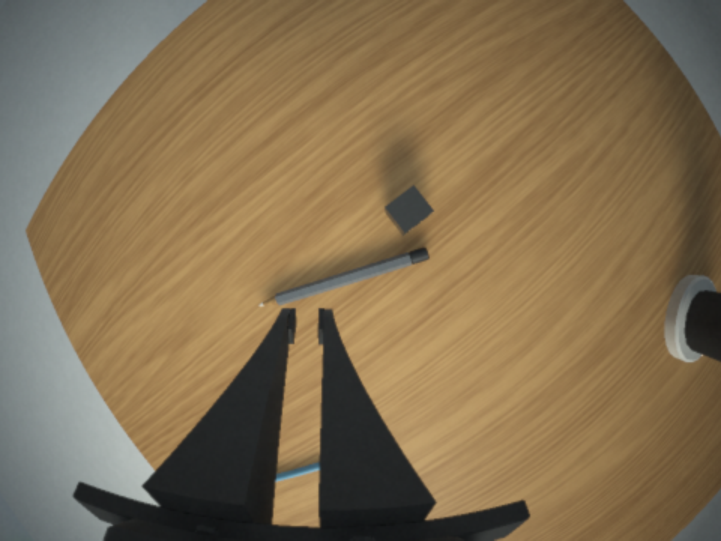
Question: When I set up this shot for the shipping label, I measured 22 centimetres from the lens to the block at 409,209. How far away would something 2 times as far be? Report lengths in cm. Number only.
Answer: 44

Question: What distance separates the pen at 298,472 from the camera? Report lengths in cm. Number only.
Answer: 26

